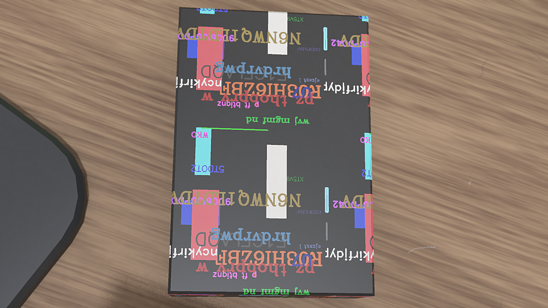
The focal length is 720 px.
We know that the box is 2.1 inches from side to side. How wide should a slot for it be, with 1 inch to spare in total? 3.1 inches.
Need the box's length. Approximately 3.1 inches.
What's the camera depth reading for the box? Approximately 7.7 inches.
